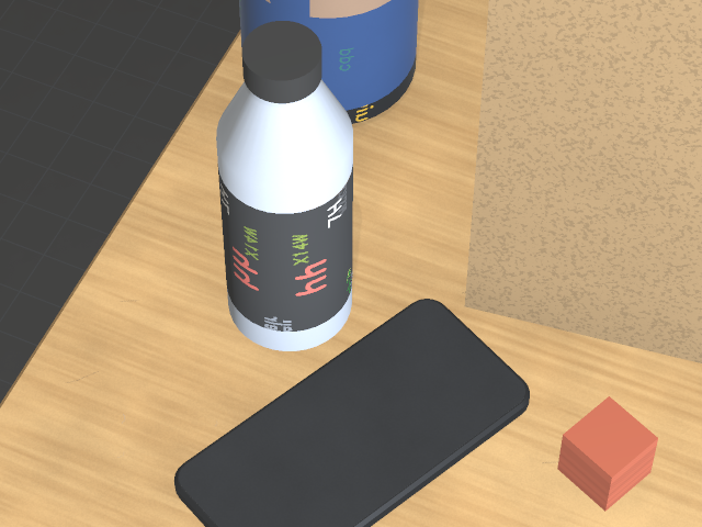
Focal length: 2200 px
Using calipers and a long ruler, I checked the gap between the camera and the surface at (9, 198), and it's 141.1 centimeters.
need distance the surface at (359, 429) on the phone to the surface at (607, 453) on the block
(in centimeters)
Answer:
7.7
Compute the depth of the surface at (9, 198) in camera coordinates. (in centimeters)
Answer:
141.1
